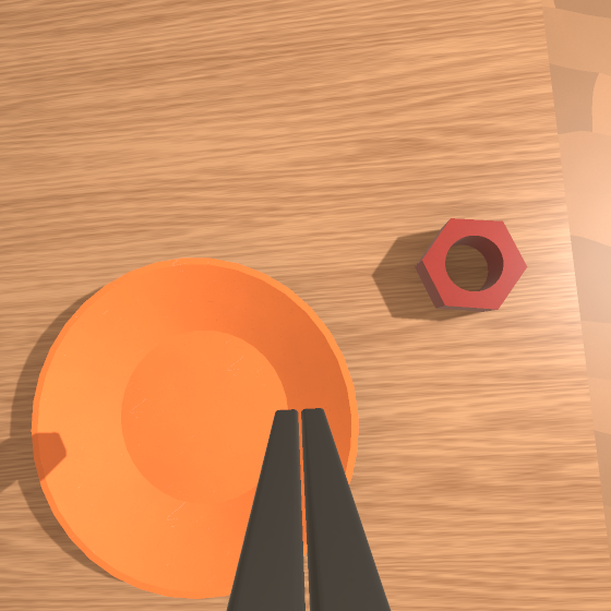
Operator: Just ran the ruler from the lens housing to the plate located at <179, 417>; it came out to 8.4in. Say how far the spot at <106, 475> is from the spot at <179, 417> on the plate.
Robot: 1.7in
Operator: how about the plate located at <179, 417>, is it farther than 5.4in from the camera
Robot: yep
